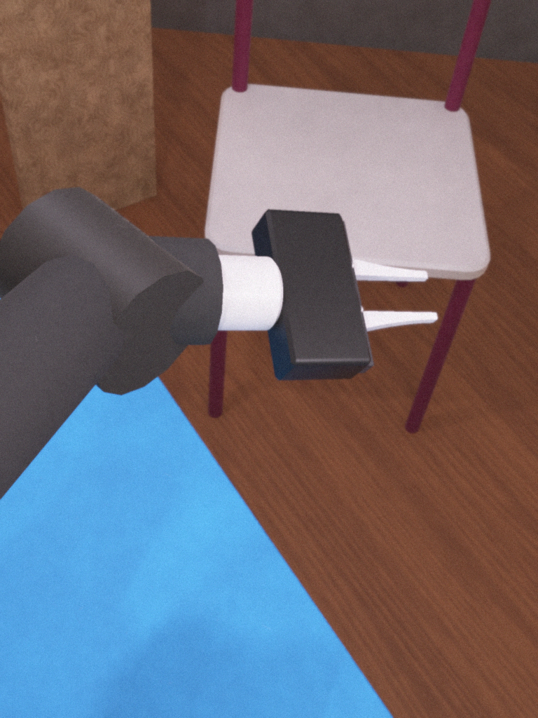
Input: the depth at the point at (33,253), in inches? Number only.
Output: 20.7
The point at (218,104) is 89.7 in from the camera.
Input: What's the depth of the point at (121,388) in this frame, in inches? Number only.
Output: 21.7
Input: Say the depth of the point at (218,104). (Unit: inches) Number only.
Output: 89.7
